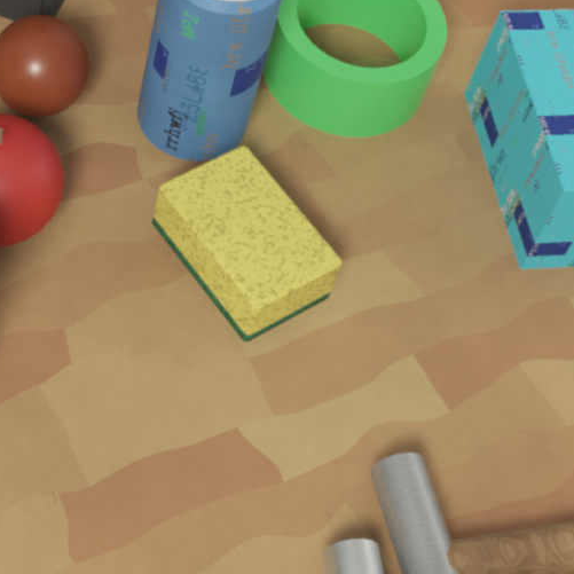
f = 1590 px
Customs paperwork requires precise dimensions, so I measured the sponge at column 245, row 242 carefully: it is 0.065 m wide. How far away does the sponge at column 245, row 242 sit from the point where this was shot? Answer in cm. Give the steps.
Actual size = 6.5 cm (given)
Endpoints: (196, 278), (293, 202)
Size in the image = √((293 − 196)² + (278 − 202)²) = 123 px
Depth = focal length × actual size / size in the image = 1590 × 6.5 / 123 = 84.0 cm
